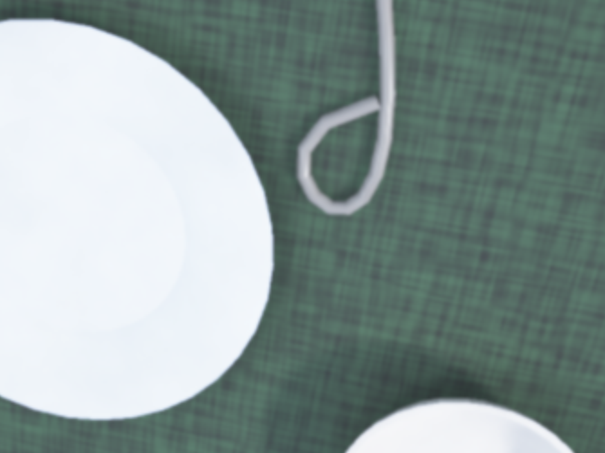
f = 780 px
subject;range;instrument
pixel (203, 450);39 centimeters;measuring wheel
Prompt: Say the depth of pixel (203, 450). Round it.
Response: 39 centimeters.

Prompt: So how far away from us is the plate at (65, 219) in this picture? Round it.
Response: 34 centimeters.

